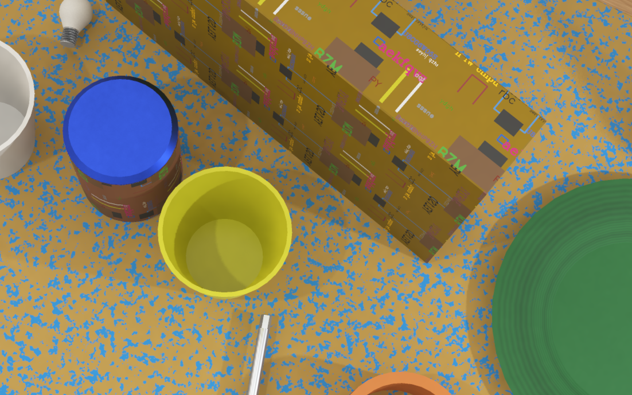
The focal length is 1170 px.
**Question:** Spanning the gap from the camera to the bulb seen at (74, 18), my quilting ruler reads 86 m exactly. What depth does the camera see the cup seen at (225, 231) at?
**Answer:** It's 84.6 centimeters away.

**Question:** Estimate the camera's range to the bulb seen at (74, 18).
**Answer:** I think there's been a mix-up: it looks like 86 centimeters, not 86 m.

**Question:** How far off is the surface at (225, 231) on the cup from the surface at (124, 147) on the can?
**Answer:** approx 12.8 centimeters

